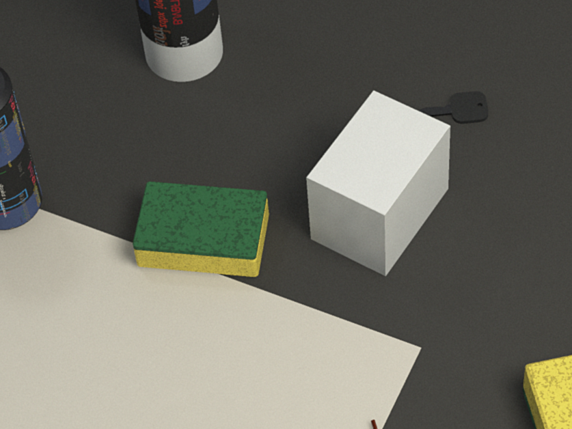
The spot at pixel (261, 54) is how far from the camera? It's 140.1 cm away.
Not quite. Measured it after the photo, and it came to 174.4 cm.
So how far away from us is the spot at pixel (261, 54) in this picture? It's 174.4 cm away.
